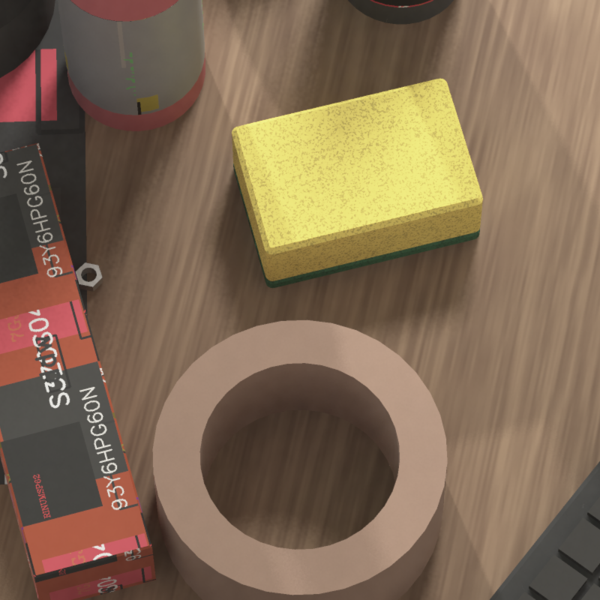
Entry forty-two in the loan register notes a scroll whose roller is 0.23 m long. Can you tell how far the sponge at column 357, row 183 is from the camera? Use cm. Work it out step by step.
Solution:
Real size ≈ 9.1 cm
Edges: (245, 209), (468, 155)
Apparent size = √((468 − 245)² + (209 − 155)²) = 229 px
Focal length ≈ 3750 px
Distance = focal length × real size ÷ apparent size = 3750 × 9.1 ÷ 229 = 149.0 cm
